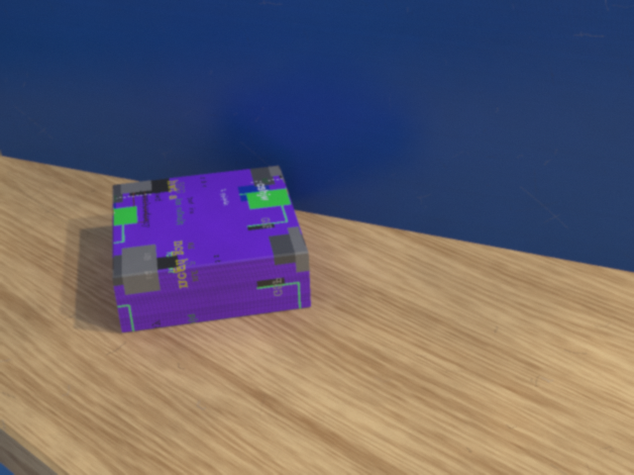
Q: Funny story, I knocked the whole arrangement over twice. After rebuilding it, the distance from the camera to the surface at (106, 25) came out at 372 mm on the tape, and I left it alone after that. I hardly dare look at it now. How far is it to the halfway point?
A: That comes to 186 mm.
